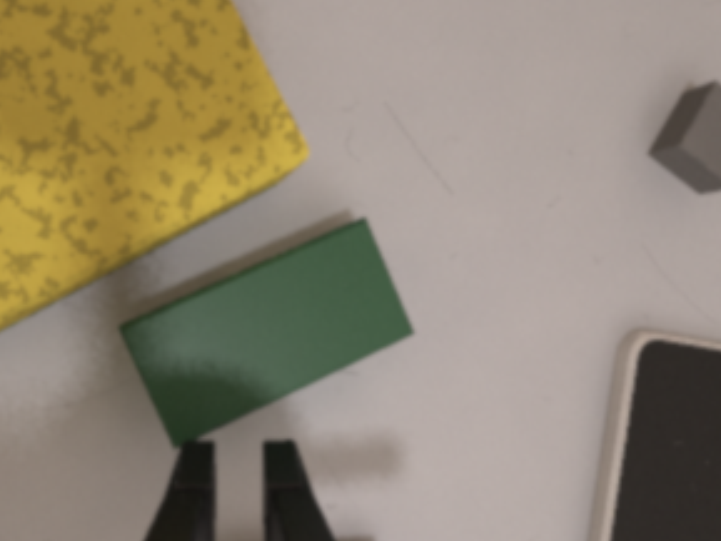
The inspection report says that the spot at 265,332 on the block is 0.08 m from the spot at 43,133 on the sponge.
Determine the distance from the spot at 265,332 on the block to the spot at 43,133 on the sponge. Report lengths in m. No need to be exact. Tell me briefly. It's 0.08 m, as stated.
